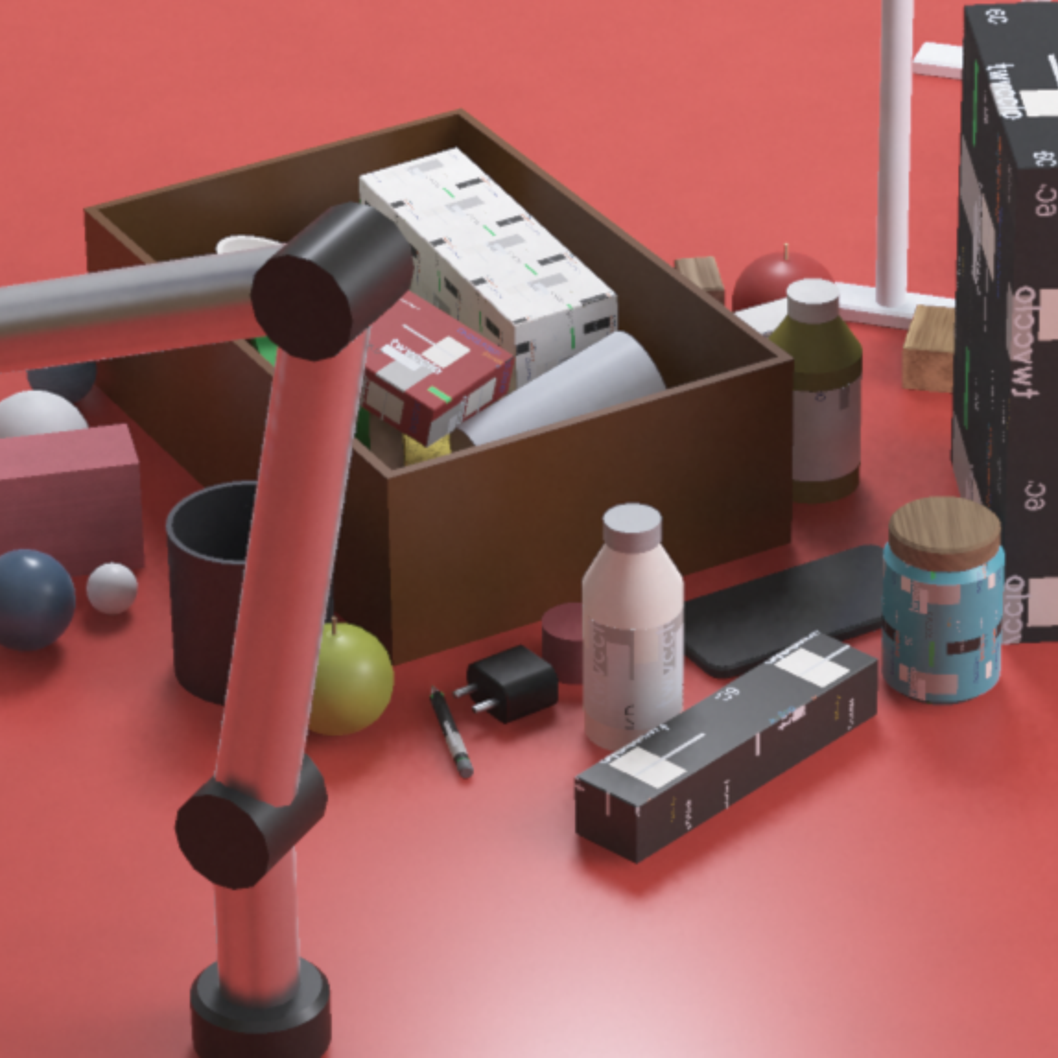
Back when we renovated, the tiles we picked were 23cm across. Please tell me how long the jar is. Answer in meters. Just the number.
0.11
